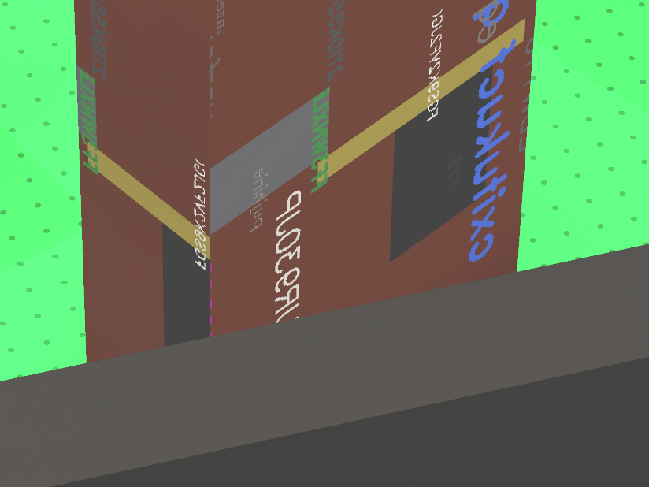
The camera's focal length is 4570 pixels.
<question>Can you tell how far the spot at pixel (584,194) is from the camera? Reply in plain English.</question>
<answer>Along the camera's viewing axis, the spot at pixel (584,194) is 1.062 metres out.</answer>
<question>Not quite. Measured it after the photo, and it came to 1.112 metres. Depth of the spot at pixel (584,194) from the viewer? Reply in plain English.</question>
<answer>The spot at pixel (584,194) is at a depth of 1.112 metres.</answer>
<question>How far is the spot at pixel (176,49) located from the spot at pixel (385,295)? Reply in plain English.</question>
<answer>Measured point to point, the spot at pixel (176,49) and the spot at pixel (385,295) are 0.124 metres apart.</answer>
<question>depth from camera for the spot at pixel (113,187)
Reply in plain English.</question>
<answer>The distance between the lens and the spot at pixel (113,187) is 0.987 metres.</answer>
